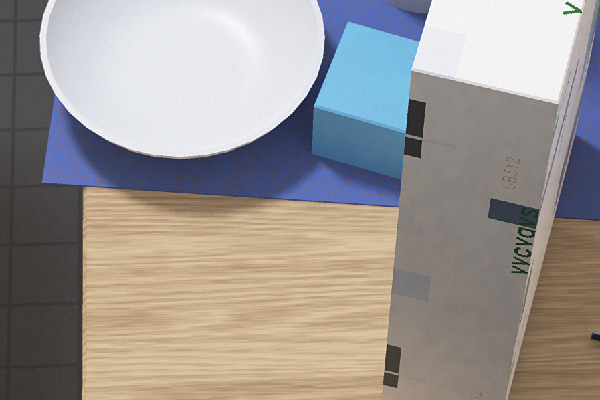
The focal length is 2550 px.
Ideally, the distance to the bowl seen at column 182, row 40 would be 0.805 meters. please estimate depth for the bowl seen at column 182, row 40 About 1.287 meters
